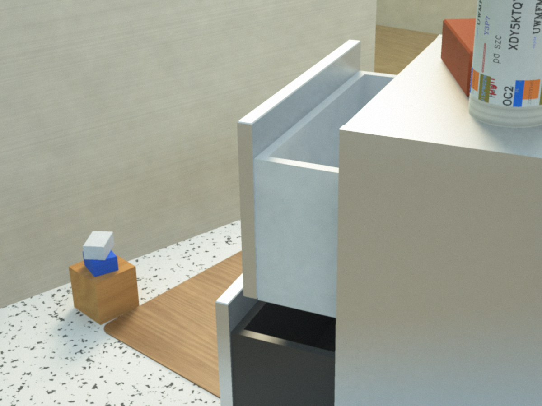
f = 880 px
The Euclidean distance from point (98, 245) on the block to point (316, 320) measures 253 mm.
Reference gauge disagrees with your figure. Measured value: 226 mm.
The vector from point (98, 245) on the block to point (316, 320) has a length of 226 mm.
